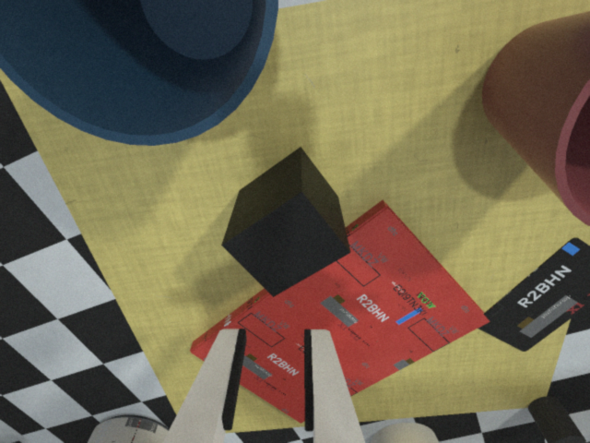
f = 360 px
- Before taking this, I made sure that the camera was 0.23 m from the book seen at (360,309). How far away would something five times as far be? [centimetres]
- It works out to 115 cm.
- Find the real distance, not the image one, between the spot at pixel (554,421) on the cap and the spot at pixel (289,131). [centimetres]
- It comes to 29.3 cm.
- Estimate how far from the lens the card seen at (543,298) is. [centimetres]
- That's 23.6 cm.
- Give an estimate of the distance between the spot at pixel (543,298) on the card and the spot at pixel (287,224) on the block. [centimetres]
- 19.5 cm
